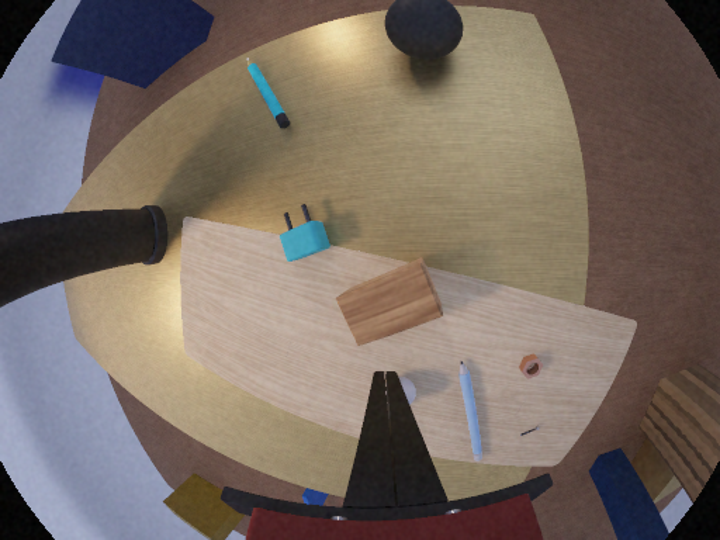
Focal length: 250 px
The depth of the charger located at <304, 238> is 20 cm.
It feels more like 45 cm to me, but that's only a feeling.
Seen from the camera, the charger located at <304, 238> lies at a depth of 20 cm.
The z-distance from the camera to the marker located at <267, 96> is 20.5 cm.
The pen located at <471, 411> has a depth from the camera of 19.8 cm.
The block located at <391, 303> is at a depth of 17.4 cm.
